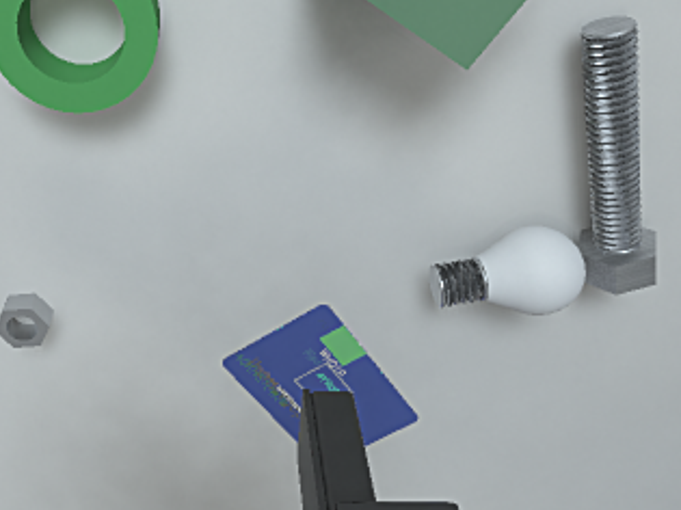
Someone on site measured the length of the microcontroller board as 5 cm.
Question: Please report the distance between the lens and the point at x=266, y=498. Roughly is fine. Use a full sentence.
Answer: The camera is separated from the point at x=266, y=498 by 35 cm.

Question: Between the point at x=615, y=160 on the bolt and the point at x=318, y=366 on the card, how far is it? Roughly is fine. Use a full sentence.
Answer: A straight line from the point at x=318, y=366 on the card to the point at x=615, y=160 on the bolt would be 14 cm long.

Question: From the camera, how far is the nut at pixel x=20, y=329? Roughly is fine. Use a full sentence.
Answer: The camera depth at the nut at pixel x=20, y=329 is 26 cm.

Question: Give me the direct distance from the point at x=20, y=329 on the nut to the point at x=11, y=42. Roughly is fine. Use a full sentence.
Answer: Taking depth into account, the point at x=20, y=329 on the nut and the point at x=11, y=42 are 13 cm apart.

